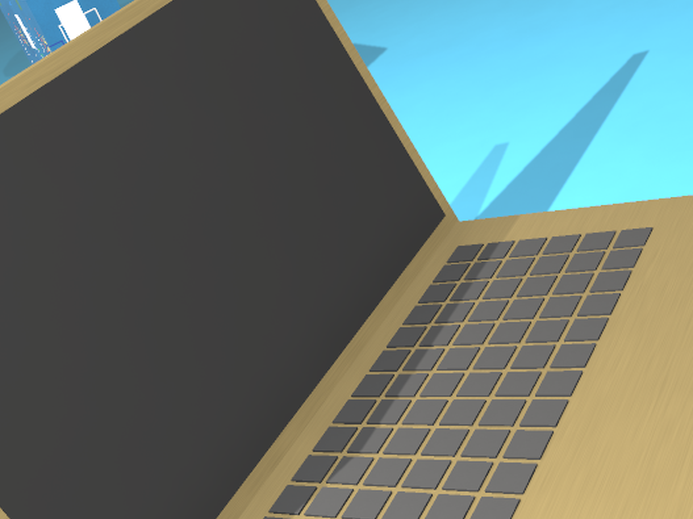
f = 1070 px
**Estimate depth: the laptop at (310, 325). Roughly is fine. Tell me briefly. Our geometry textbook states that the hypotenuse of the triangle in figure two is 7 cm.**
Around 51 cm.

